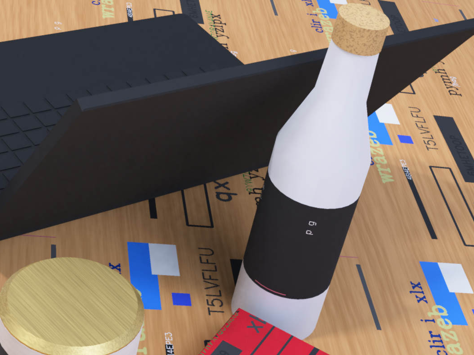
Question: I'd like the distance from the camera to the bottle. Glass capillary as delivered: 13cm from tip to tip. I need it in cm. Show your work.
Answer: True span ≈ 5.9 cm
Endpoints: (272, 152), (364, 182)
Span in pixels = √((364 - 272)² + (182 - 152)²) = 97 px
Focal length ≈ 1120 px
Depth = focal length × true span / span in pixels = 1120 × 5.9 / 97 = 68.1 cm
